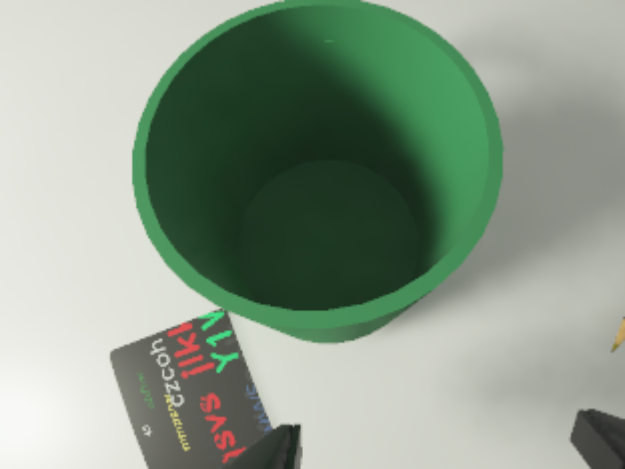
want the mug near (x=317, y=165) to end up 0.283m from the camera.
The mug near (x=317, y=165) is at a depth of 0.168m.
